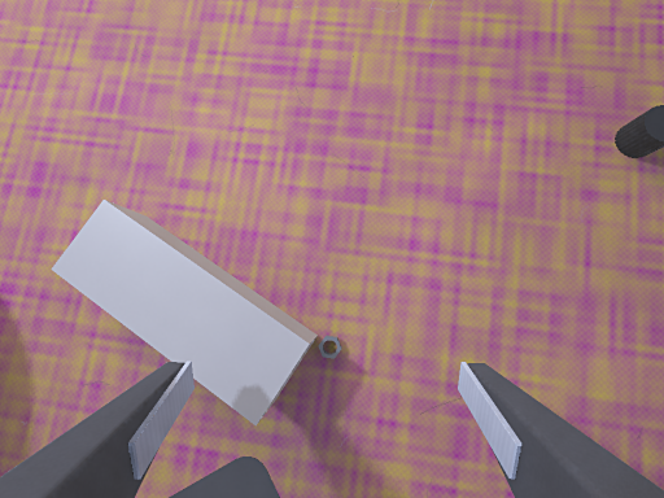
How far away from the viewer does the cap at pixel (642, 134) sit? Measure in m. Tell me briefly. Along the camera's viewing axis, the cap at pixel (642, 134) is 0.151 meters out.
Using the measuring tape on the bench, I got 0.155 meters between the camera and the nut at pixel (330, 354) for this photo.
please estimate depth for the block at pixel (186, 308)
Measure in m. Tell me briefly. Seen from the camera, the block at pixel (186, 308) lies at a depth of 0.136 meters.
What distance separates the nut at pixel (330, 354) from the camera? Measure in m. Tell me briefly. Along the camera's viewing axis, the nut at pixel (330, 354) is 0.155 meters out.
